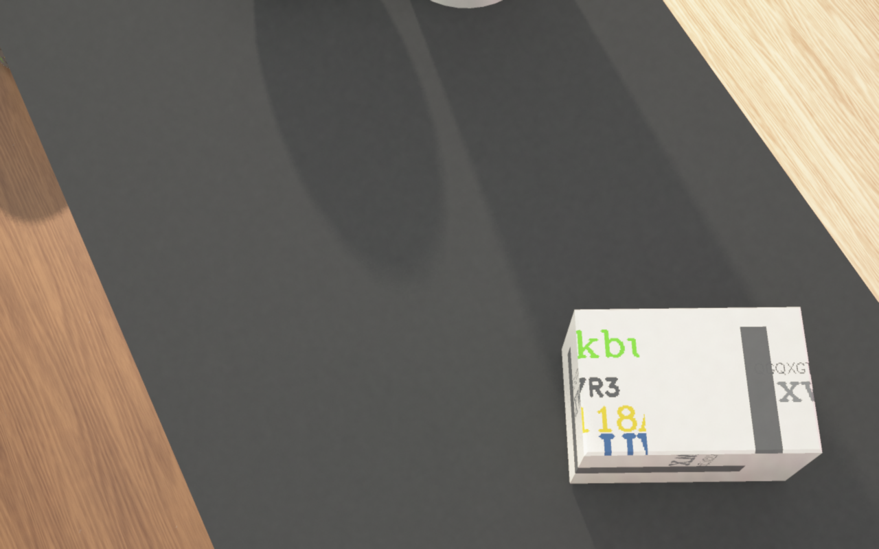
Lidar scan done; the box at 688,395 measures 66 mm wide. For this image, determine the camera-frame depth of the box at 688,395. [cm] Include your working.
Real size = 6.6 cm (your figure)
Opposite edges: (564, 396), (812, 393)
Size in pixels = sqrt((812 - 564)^2 + (396 - 393)^2) = 248 px
Focal length: about 1110 px
Depth = focal length * real size / size in pixels = 1110 * 6.6 / 248 = 29.5 cm
